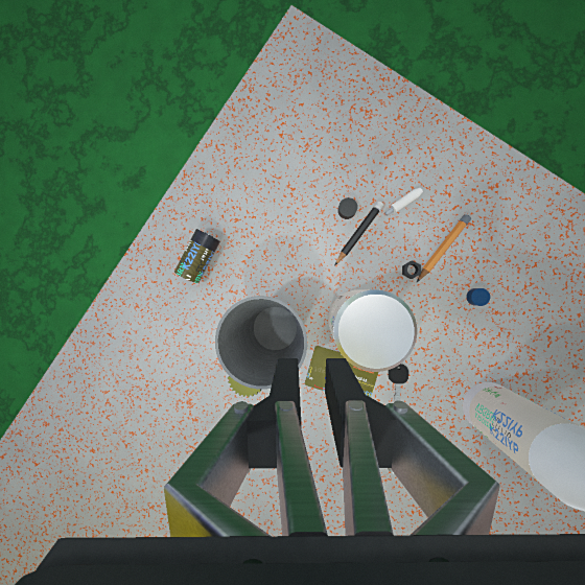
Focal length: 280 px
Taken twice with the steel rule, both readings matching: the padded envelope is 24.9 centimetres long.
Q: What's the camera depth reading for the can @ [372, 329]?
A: 24.8 centimetres
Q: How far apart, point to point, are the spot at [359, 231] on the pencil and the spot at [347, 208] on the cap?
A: 3.2 centimetres
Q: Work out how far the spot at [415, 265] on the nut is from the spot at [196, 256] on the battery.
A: 26.8 centimetres
